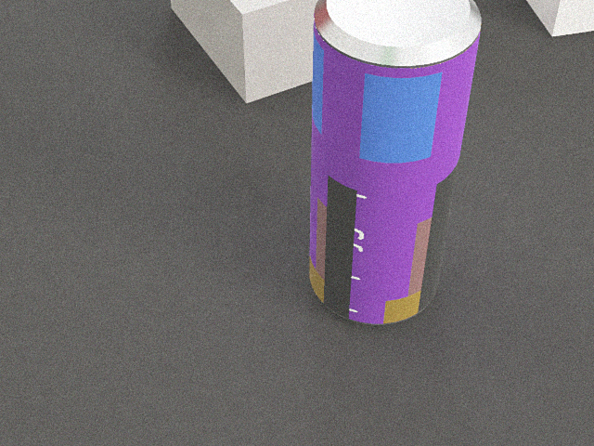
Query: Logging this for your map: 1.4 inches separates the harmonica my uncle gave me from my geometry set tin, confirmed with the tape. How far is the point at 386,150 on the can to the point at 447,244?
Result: 4 inches
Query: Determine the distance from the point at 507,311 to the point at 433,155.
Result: 4 inches
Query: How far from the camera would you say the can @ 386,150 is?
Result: 12 inches
